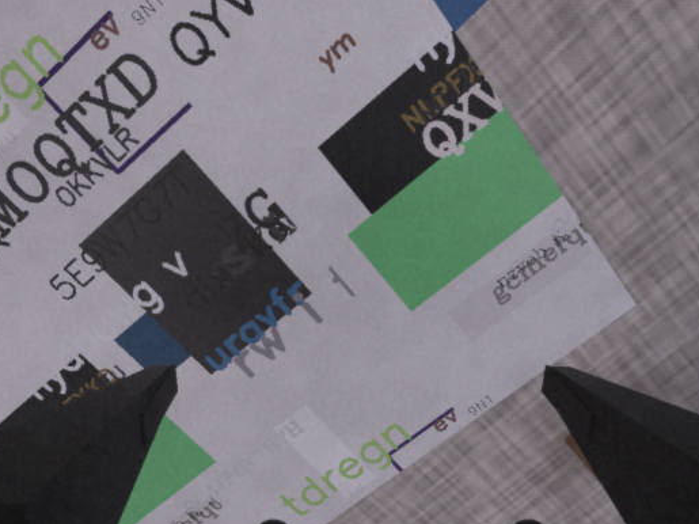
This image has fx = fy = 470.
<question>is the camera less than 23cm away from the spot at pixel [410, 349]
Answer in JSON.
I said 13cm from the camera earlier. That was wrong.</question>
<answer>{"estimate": true}</answer>
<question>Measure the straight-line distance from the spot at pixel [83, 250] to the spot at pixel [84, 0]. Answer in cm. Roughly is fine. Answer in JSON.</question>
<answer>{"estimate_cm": 7}</answer>
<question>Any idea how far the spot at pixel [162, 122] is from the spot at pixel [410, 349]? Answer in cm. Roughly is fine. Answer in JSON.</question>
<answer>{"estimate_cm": 11}</answer>
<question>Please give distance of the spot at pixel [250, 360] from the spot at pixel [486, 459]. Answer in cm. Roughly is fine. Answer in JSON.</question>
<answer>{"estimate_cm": 10}</answer>
